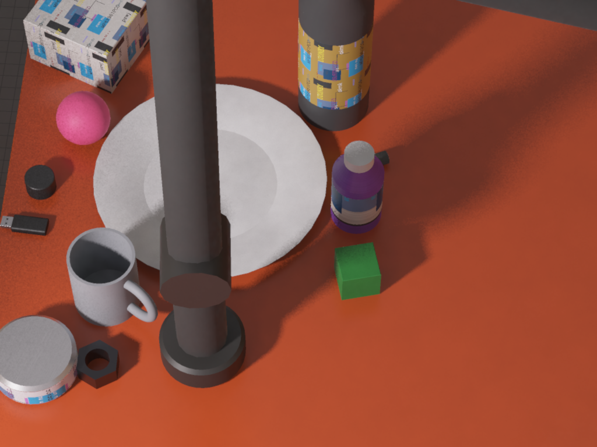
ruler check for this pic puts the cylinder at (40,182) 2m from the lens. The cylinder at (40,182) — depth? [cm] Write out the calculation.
Distance ≈ 200.0 cm, as given
There's nothing to calculate: the depth is 200.0 cm.
